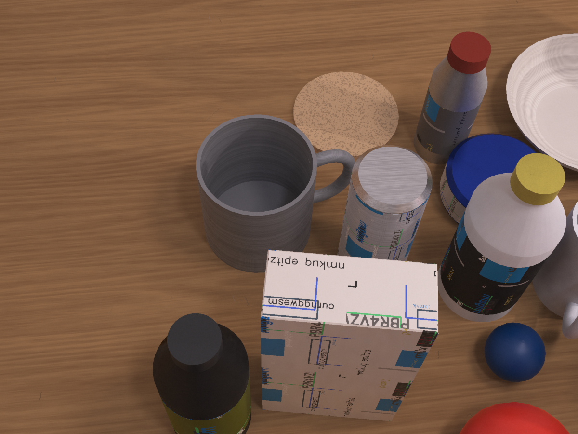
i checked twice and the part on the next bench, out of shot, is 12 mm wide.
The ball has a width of 42 mm.
